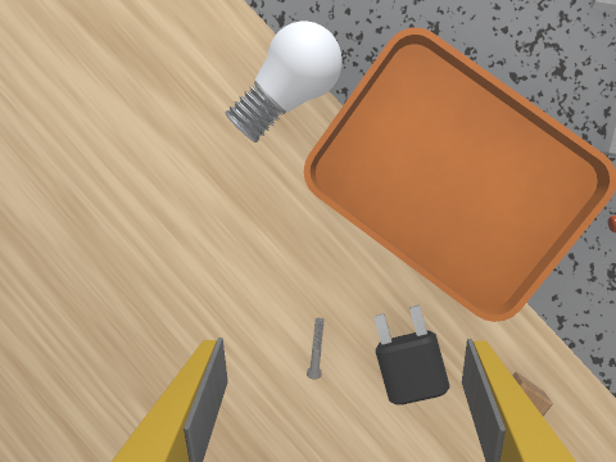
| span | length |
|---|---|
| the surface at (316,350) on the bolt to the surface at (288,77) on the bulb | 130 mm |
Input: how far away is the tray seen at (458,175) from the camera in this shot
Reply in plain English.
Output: 229 mm from the camera.
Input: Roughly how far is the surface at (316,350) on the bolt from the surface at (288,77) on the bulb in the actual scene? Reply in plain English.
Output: The answer is 130 mm.
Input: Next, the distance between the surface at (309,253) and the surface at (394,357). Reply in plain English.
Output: I get 65 mm.
